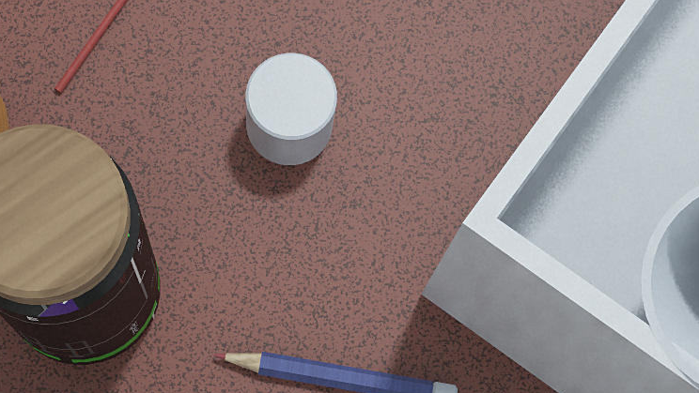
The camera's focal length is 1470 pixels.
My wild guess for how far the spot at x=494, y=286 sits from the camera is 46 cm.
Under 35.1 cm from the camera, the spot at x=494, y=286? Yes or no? no
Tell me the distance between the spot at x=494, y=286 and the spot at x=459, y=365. About 7.9 cm.
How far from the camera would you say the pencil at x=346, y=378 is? Looks like 56.6 cm.
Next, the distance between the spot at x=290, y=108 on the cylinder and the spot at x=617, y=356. ~15.9 cm
